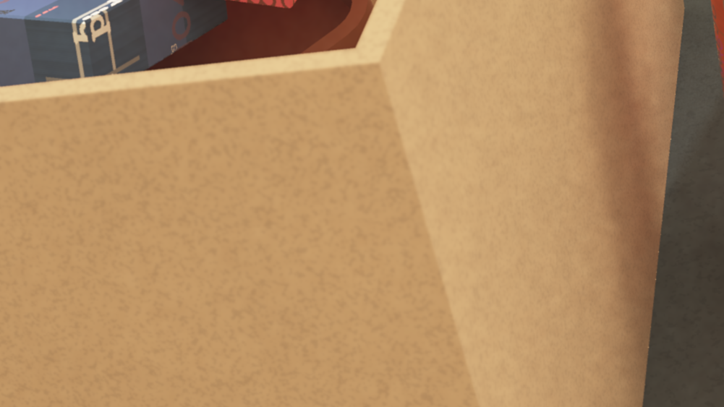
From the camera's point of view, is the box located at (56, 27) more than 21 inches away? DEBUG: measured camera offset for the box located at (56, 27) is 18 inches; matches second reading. no
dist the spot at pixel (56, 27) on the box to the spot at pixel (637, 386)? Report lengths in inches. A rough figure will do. Straight line: 9 inches.
